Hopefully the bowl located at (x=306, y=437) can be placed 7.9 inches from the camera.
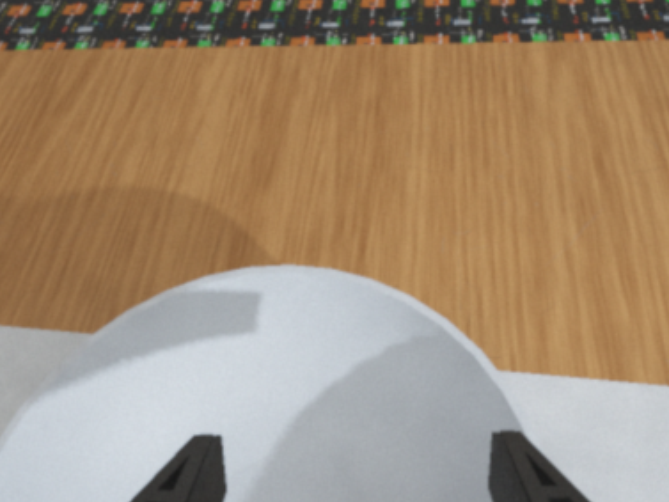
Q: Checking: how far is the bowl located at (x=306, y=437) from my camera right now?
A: I'd estimate 9.1 inches.
